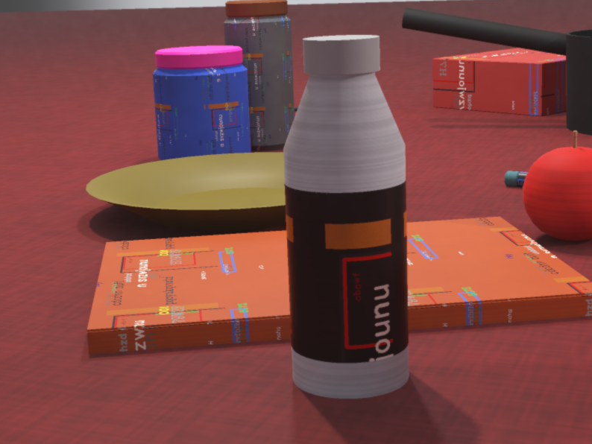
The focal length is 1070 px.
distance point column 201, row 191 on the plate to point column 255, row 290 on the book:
11.8 inches.
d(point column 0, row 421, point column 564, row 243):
14.4 inches.
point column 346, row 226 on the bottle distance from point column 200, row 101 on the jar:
21.4 inches.
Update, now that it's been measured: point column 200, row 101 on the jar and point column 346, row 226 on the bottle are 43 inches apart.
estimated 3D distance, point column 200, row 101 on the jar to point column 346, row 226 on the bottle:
43 inches.
